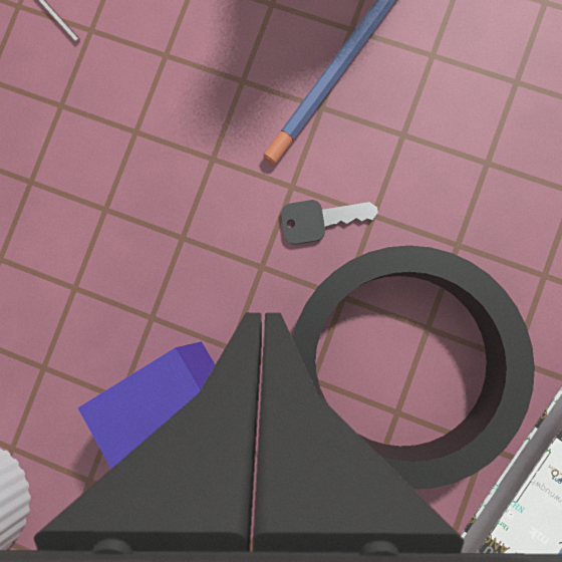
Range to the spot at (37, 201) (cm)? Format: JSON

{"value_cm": 24.3}

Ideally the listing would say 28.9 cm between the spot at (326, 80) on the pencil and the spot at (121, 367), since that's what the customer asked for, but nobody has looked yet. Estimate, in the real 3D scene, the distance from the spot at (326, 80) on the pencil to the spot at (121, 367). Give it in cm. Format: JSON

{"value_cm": 16.3}

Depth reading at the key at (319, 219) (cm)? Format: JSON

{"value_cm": 22.9}

